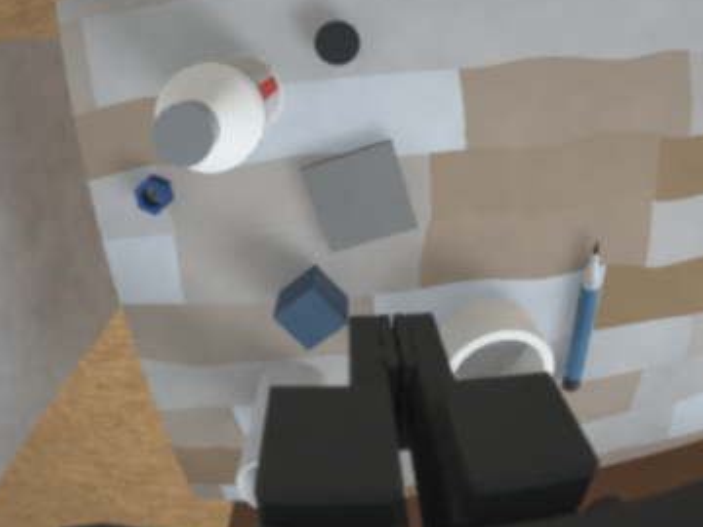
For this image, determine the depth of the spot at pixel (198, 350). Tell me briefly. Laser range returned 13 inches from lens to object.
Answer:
The depth is 13 inches.
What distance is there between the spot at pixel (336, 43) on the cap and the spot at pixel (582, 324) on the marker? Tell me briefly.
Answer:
It comes to 9 inches.
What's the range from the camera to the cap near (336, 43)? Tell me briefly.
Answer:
That's 9 inches.
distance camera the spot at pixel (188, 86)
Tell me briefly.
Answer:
7 inches from the camera.
